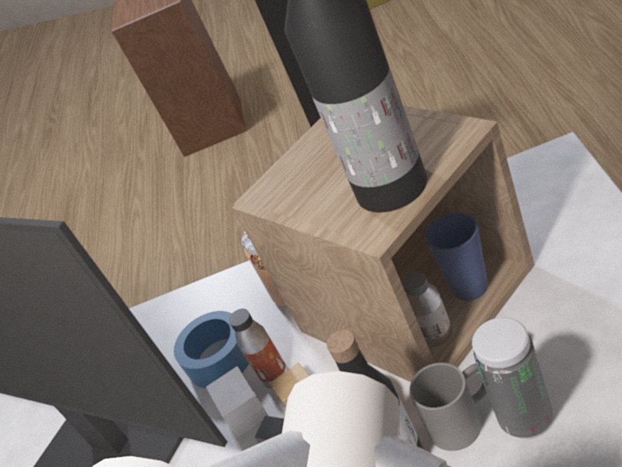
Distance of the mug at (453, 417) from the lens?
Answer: 36.8in
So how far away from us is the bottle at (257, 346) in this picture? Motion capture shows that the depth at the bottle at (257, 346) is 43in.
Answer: 43in
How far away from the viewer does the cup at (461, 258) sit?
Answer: 41.4in
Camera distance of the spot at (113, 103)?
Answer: 146.4in
